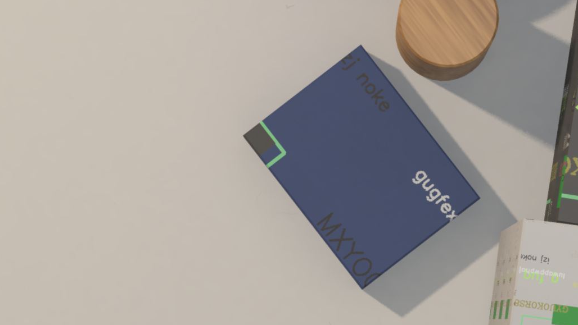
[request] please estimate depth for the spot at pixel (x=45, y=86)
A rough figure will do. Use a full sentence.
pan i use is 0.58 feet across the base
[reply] Measured from the camera, the spot at pixel (x=45, y=86) is 5 feet away.
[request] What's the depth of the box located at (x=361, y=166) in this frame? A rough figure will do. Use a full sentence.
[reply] Seen from the camera, the box located at (x=361, y=166) lies at a depth of 5 feet.
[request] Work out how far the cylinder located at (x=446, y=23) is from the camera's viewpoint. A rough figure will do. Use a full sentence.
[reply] The depth of the cylinder located at (x=446, y=23) is 5 feet.
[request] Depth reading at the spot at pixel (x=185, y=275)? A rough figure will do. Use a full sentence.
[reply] The range from the camera to the spot at pixel (x=185, y=275) is 5 feet.
